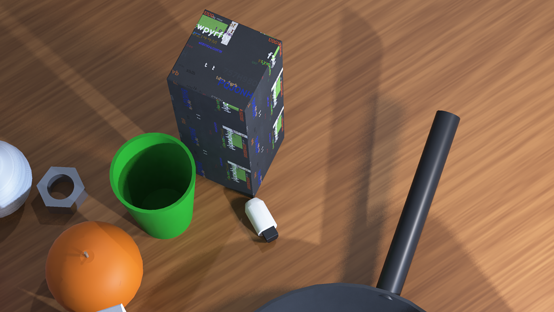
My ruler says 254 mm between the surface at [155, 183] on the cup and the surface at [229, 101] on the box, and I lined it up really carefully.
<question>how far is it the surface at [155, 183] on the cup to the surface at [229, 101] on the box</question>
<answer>254 mm</answer>
